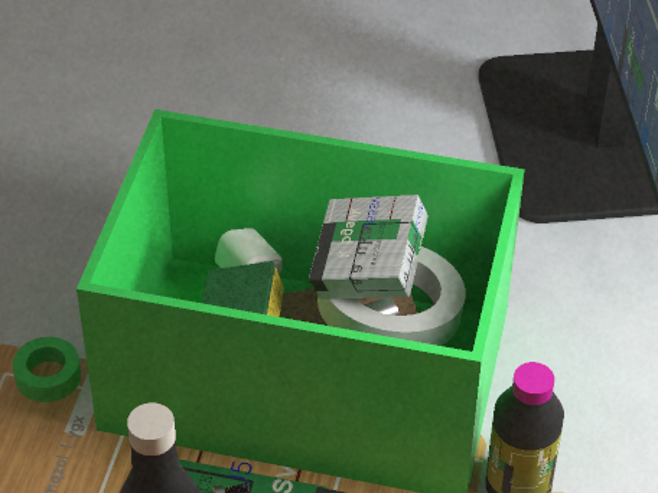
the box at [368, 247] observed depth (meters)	1.38
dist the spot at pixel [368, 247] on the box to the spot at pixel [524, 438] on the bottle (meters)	0.19
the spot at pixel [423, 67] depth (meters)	1.75
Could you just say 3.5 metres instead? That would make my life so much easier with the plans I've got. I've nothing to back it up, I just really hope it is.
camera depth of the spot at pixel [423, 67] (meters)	1.75
